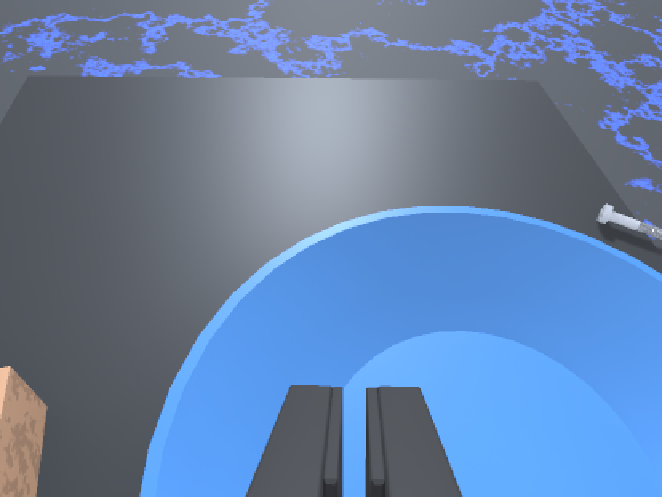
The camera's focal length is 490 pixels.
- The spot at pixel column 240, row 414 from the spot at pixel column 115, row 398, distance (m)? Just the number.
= 0.04
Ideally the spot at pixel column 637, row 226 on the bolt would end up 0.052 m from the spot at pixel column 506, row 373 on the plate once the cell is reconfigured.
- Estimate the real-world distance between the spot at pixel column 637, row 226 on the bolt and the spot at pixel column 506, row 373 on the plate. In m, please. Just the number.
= 0.091
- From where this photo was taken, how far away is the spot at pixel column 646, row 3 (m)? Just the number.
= 0.345
